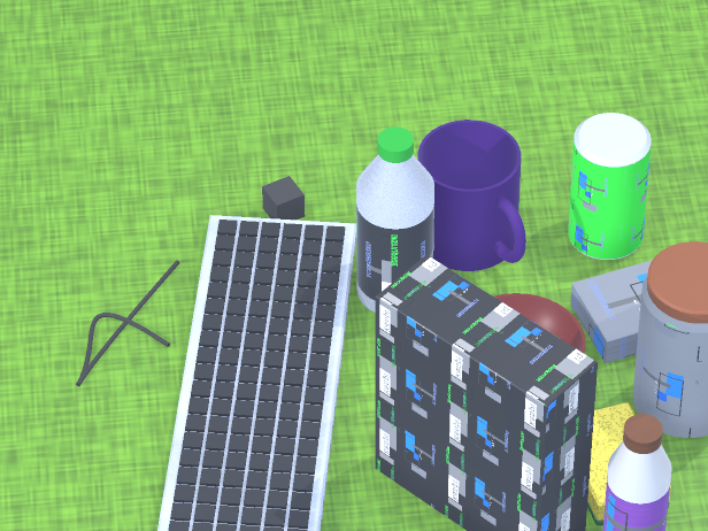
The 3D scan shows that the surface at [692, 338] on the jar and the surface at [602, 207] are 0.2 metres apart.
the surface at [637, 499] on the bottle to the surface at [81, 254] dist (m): 0.5
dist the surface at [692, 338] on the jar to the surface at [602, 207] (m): 0.2
